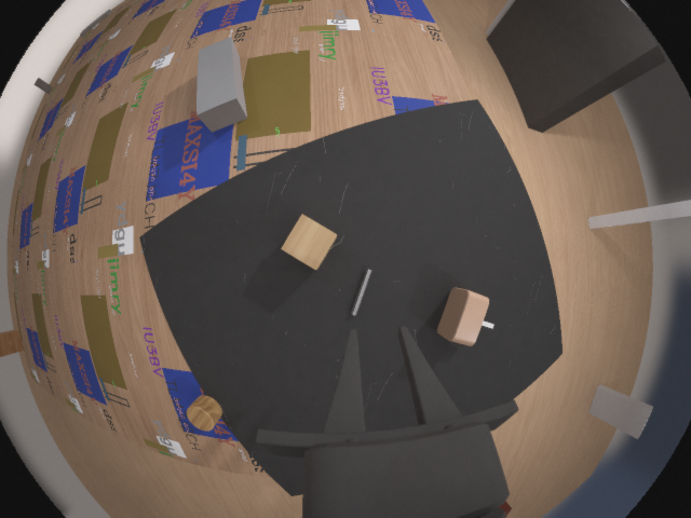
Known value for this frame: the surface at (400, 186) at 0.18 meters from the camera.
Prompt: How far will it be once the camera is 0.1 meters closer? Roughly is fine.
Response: Going by the figure you gave, it's 0.08 meters.

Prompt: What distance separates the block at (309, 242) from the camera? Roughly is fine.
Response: It's 0.15 meters away.

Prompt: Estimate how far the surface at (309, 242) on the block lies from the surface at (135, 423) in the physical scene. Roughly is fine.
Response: 0.32 meters

